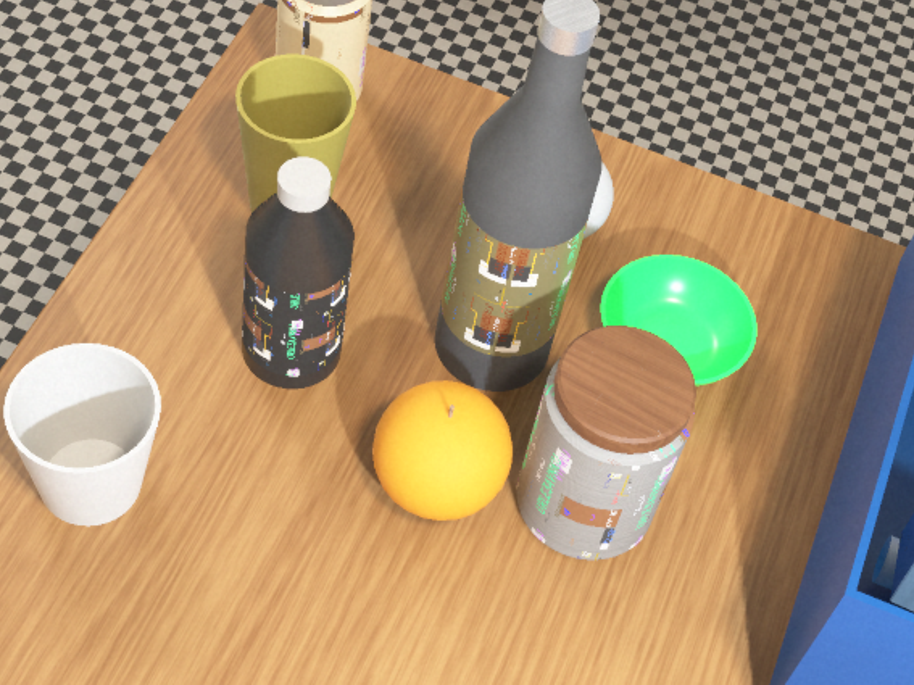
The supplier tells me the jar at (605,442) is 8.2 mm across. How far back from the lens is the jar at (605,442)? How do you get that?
8.2 mm can't be right, so I'll go by the picture.
Physical size: about 8.2 cm
Opposite edges: (537, 413), (672, 471)
Size in the image = sqrt((672 - 537)^2 + (471 - 413)^2) = 147 px
Focal length: about 1720 px
Depth = focal length * physical size / size in the image = 1720 * 8.2 / 147 = 95.9 cm
